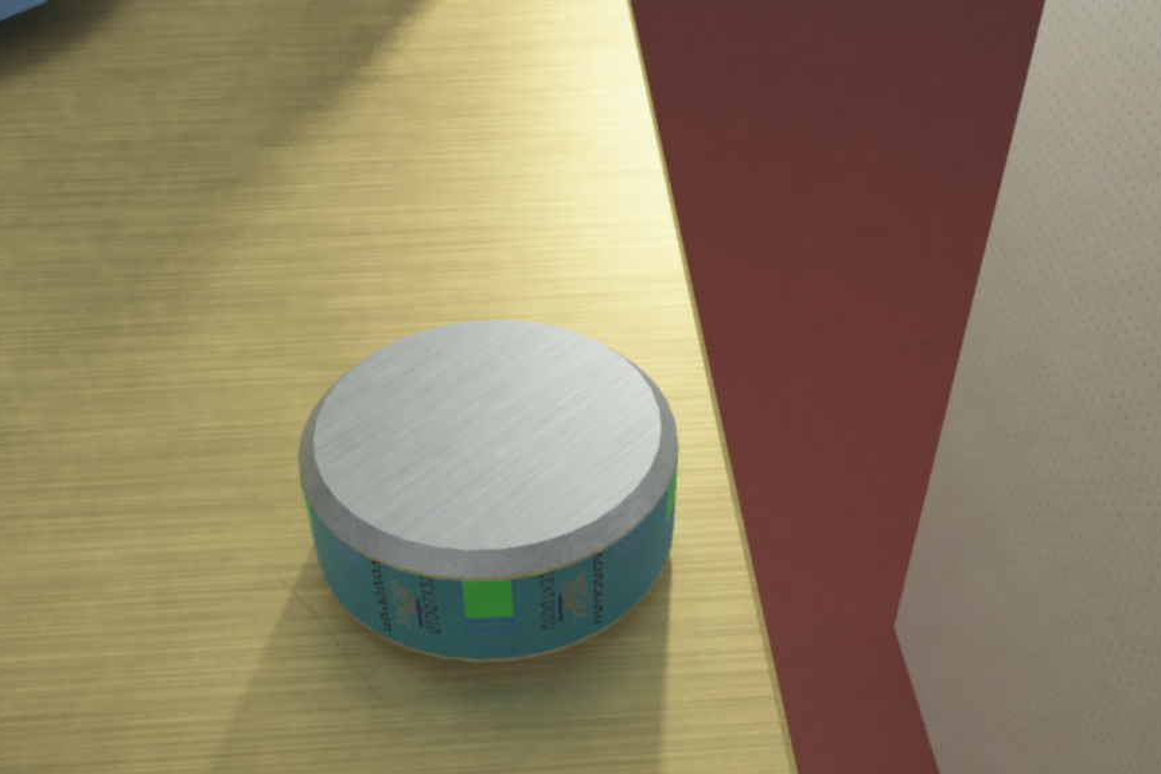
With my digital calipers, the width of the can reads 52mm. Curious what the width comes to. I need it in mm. 52 millimeters
